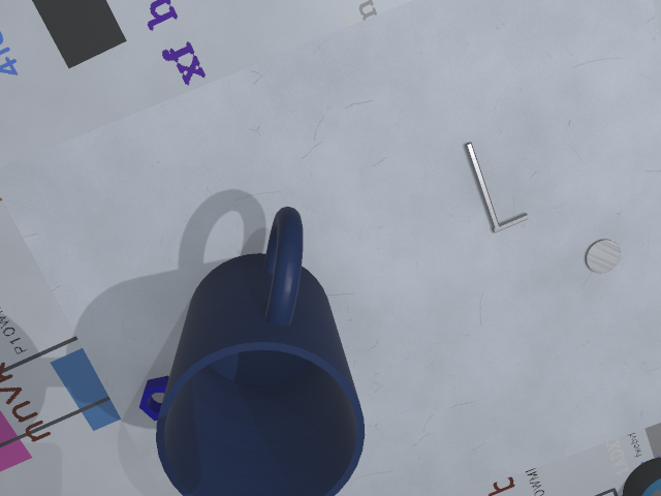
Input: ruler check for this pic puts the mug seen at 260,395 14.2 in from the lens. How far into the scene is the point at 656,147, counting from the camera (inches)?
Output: 14.3
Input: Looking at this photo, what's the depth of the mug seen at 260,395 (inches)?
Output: 14.2
